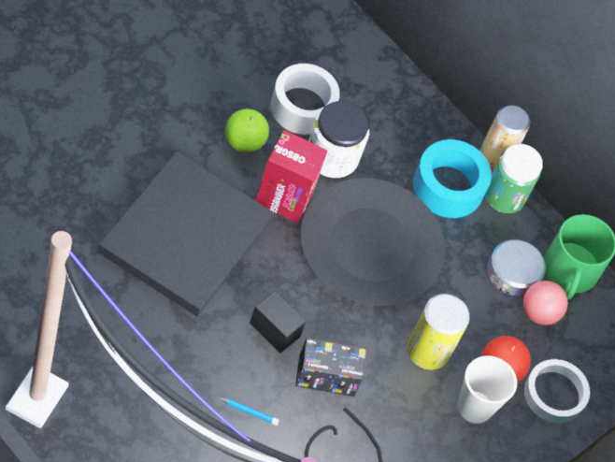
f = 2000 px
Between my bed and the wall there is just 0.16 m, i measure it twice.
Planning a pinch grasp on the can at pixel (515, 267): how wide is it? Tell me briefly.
Measured across, the can at pixel (515, 267) comes to 0.09 m.

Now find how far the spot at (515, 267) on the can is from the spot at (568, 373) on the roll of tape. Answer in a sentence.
A straight line from the spot at (568, 373) on the roll of tape to the spot at (515, 267) on the can would be 0.18 m long.

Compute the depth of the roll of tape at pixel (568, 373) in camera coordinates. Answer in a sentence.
Relative to the camera, the roll of tape at pixel (568, 373) sits at a depth of 3 m.

